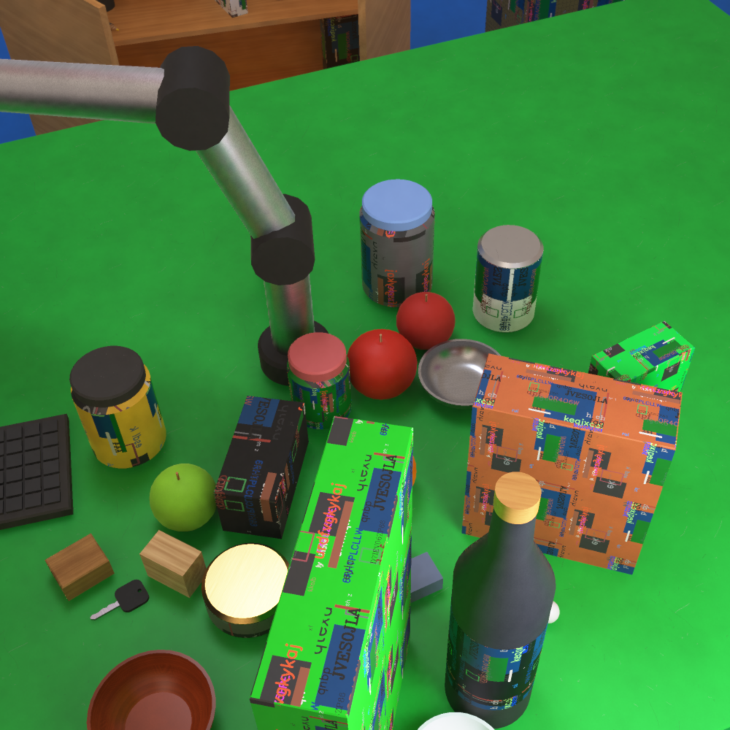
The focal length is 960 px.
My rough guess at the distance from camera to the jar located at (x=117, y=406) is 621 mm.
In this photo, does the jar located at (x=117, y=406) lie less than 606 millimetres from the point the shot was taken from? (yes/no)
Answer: No
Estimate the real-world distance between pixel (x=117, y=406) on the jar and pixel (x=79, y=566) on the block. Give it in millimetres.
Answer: 158 millimetres
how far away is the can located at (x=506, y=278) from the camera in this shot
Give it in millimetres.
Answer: 1076 millimetres
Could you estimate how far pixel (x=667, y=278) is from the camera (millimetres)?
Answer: 1201 millimetres
